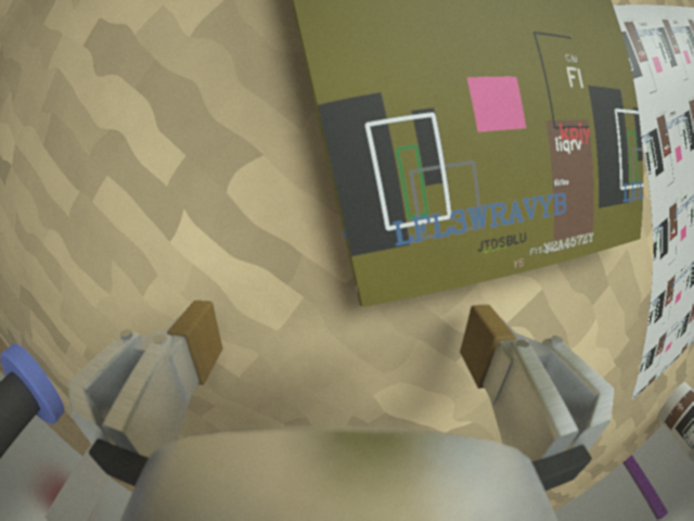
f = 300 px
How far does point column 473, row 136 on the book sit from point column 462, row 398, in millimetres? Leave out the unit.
131
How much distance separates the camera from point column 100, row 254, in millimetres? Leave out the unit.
115
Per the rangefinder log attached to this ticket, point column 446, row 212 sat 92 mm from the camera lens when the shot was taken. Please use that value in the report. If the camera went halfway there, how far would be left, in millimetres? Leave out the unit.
46
